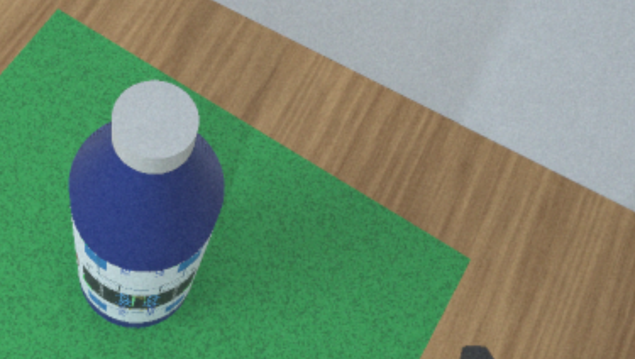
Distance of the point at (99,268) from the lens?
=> 12.8 in
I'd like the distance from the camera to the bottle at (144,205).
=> 10.9 in
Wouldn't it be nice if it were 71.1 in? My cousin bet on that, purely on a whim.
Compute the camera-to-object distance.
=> 10.9 in
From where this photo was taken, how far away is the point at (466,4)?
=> 64.1 in
